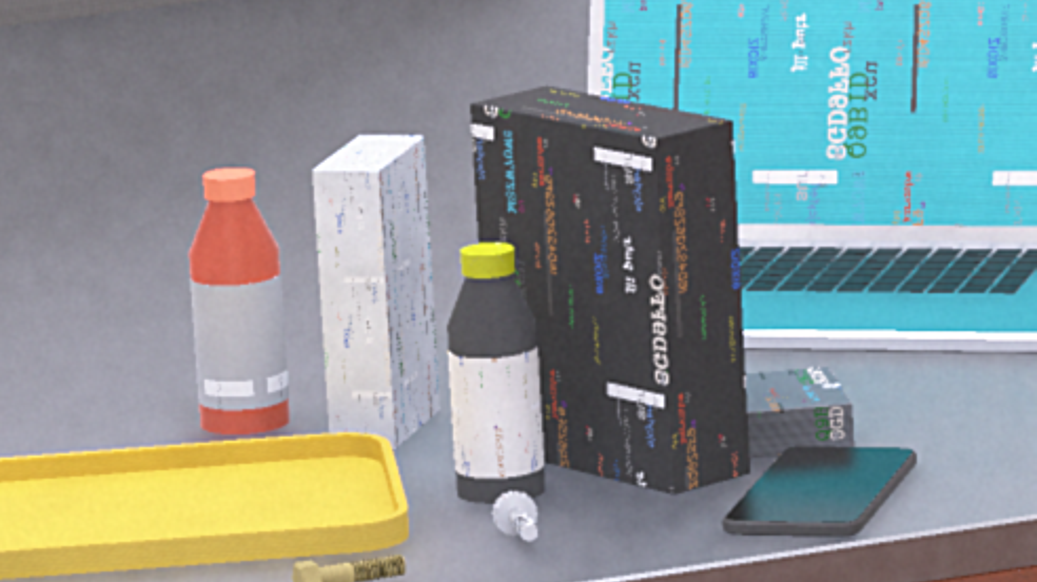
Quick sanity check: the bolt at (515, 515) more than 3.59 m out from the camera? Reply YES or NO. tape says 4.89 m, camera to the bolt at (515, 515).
YES

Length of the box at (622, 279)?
0.27 m

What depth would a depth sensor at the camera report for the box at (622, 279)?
4.98 m

